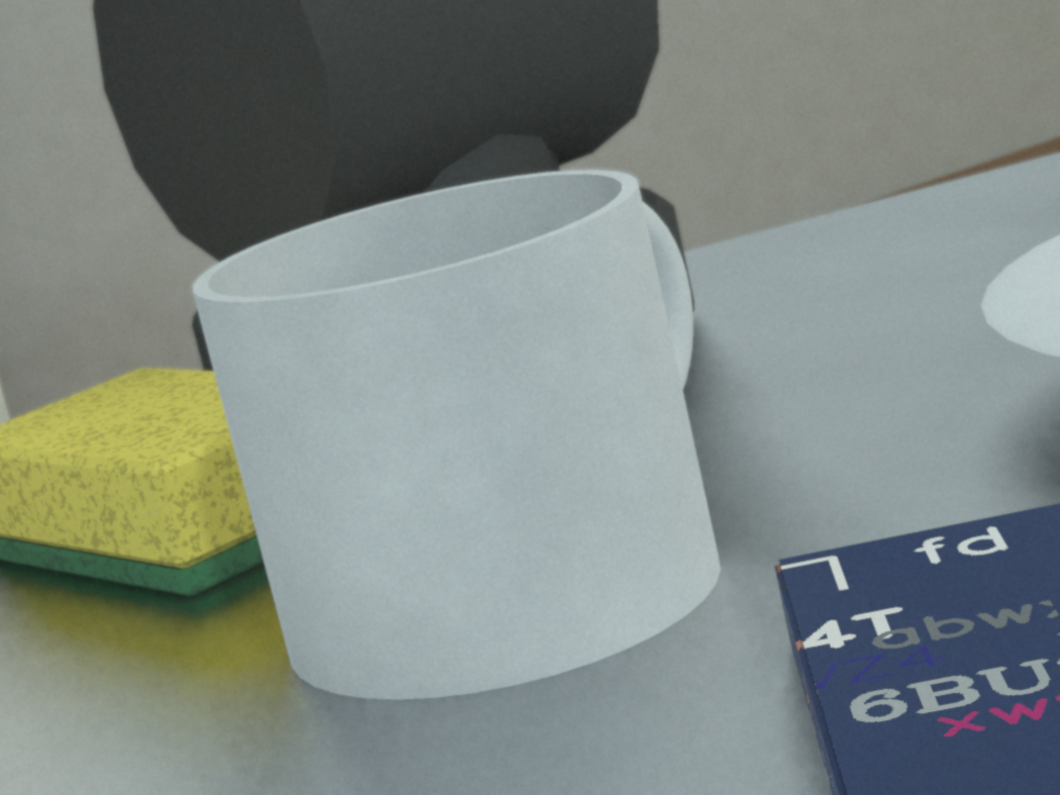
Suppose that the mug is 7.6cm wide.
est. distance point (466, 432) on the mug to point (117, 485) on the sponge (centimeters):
12.2
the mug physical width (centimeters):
7.6
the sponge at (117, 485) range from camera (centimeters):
46.8
